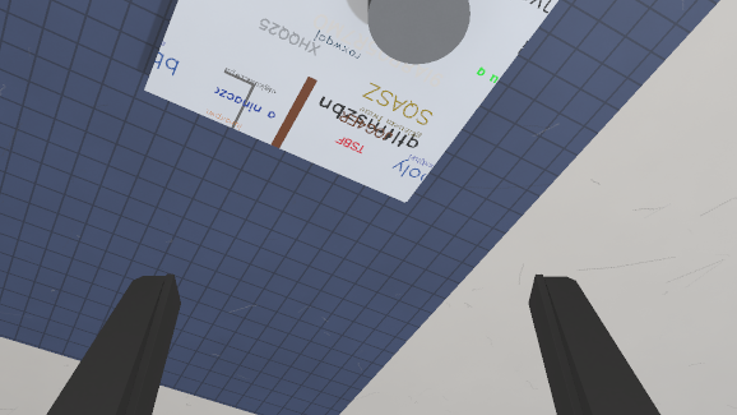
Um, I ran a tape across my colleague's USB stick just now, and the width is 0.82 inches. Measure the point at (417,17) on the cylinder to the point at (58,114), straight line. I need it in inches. Roughly 7 inches
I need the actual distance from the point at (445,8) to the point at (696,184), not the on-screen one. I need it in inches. Roughly 7 inches
